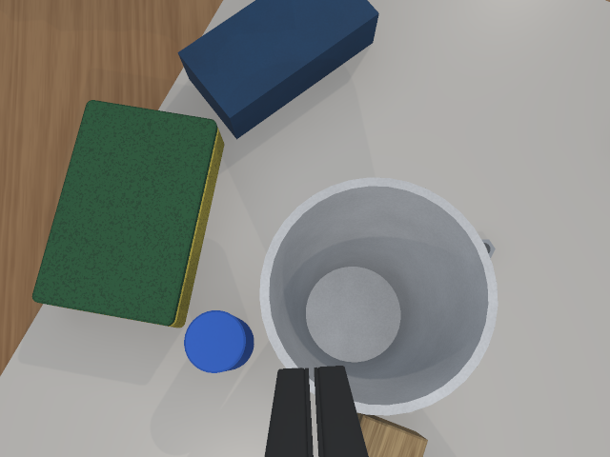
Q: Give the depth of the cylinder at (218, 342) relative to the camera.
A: Maybe 0.235 meters.
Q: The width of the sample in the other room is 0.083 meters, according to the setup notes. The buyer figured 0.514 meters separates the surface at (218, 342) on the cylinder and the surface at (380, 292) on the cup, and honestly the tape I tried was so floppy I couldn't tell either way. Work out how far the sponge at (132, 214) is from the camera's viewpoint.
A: 0.259 meters from the camera.
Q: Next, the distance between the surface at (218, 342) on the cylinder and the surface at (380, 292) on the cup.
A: ~0.086 meters
